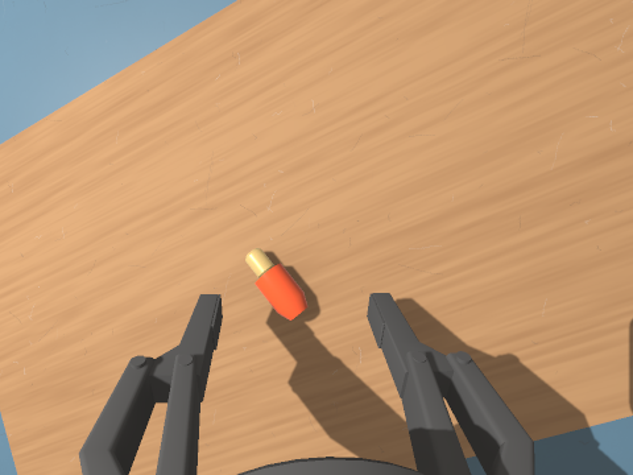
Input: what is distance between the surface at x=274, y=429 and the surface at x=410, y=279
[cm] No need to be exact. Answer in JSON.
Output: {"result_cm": 11}
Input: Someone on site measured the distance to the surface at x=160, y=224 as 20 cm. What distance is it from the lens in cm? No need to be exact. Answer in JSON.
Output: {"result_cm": 20}
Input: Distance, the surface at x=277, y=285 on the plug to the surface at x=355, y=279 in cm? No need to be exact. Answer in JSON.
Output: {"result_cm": 4}
